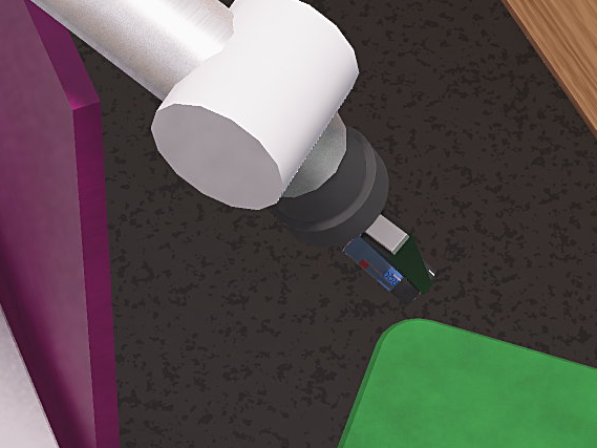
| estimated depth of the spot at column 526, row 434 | 2.52 m. |
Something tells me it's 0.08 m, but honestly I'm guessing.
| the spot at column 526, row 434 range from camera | 2.52 m. |
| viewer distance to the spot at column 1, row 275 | 2.46 m. |
